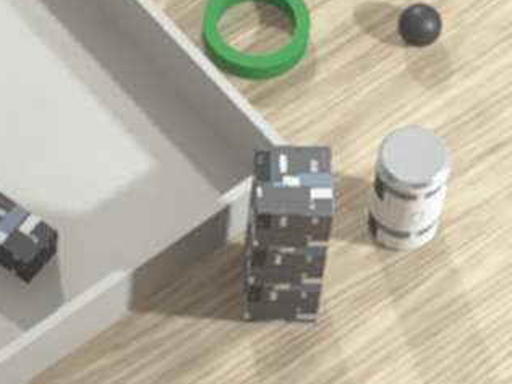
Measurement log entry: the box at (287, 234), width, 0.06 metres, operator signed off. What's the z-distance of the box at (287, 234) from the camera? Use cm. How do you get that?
Actual size = 6.0 cm (from the question)
Edges: (247, 229), (328, 238)
Size in the image = √((328 - 247)² + (238 - 229)²) = 81 px
Focal length ≈ 3660 px
Distance from the camera = focal length · actual size / size in the image = 3660 · 6.0 / 81 = 271.1 cm
